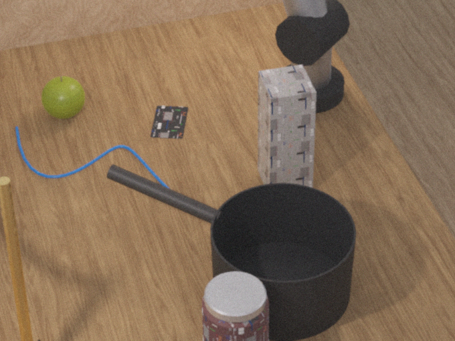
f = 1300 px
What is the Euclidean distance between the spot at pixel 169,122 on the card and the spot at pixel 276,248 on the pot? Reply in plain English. Close to 0.35 m.
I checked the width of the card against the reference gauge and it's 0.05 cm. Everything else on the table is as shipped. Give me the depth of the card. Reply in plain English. Around 2.17 m.
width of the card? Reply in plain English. 0.05 cm can't be right. It looks like about 0.05 m.
